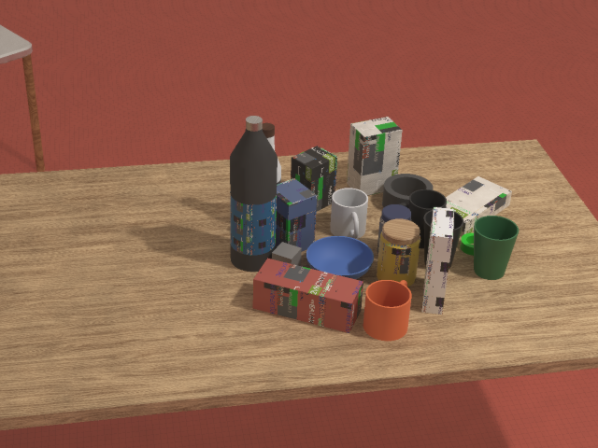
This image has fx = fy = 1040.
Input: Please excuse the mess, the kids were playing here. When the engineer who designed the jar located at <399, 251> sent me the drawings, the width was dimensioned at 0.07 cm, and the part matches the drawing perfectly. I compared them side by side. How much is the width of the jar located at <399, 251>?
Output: Roughly 0.07 m. The 0.07 cm figure must have the wrong number or unit.
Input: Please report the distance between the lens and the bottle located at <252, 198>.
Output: 1.92 m
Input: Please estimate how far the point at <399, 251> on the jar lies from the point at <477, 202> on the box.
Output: 0.33 m
